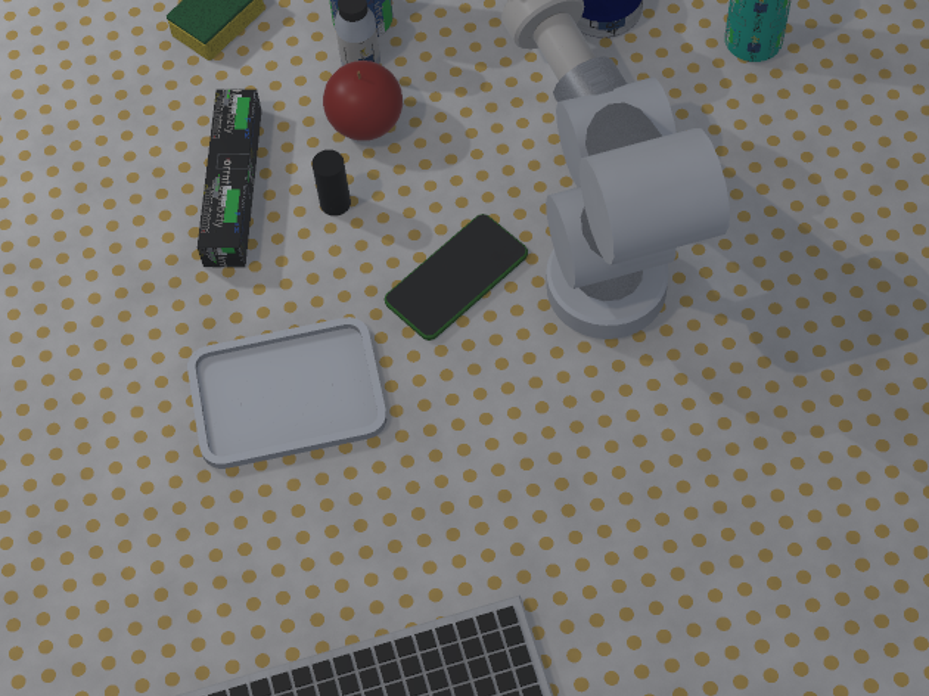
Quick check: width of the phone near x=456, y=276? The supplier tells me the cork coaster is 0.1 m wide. 0.07 m.
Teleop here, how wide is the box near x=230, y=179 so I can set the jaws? 0.05 m.
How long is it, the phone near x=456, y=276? 0.14 m.
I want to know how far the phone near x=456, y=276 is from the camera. 1.75 m.
